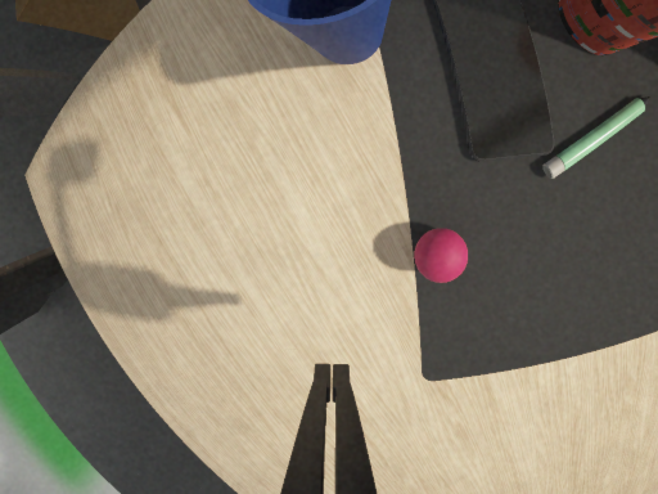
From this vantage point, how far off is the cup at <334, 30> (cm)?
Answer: 12.3 cm.
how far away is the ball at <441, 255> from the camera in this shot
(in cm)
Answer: 20.3 cm.
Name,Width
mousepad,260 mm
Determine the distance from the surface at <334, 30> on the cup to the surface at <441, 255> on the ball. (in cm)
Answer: 15.1 cm.
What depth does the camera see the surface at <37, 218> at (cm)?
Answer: 133.2 cm.
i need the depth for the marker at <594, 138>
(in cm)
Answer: 17.6 cm.
